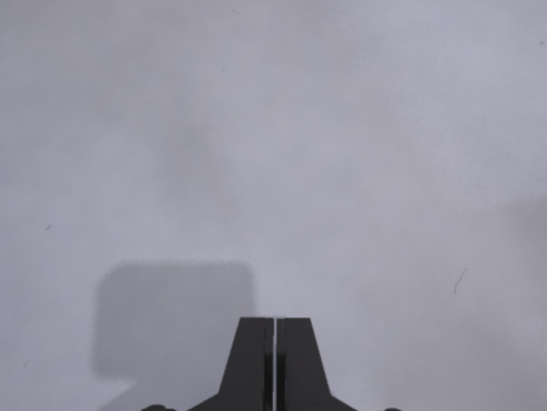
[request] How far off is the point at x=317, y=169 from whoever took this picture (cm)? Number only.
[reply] 18.9
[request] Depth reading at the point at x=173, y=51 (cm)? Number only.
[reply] 22.1
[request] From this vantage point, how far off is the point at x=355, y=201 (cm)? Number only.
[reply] 18.2
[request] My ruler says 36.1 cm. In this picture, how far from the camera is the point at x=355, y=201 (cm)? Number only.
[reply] 36.1
